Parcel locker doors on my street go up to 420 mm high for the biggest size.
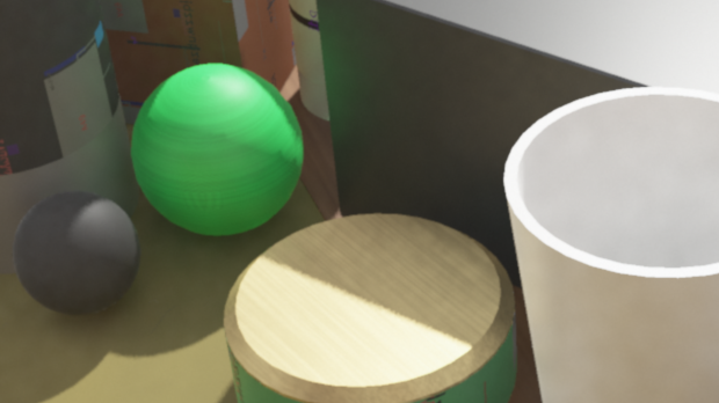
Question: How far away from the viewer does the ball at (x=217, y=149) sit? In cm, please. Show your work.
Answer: Real span ≈ 5.5 cm
Edge pixels: (156, 89), (277, 210)
Span in the image = √((277 - 156)² + (210 - 89)²) = 171 px
Focal length ≈ 1630 px
Depth = focal length × real span / span in the image = 1630 × 5.5 / 171 = 52.4 cm
